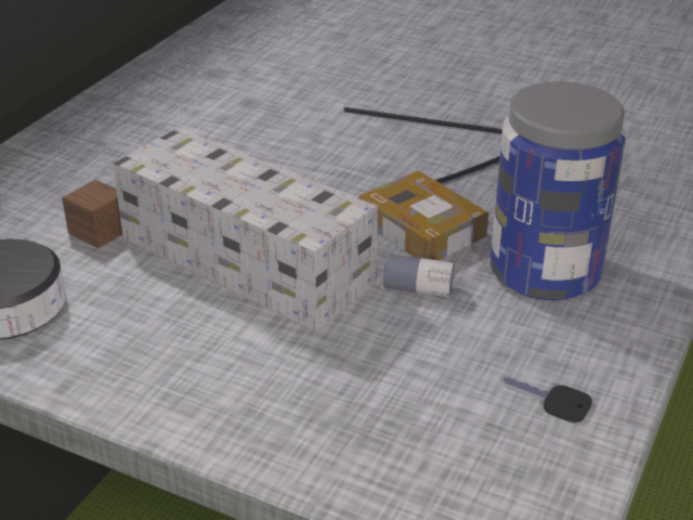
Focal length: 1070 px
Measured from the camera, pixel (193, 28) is 121.5 centimeters away.
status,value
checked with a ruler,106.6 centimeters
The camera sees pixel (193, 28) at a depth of 106.6 centimeters.
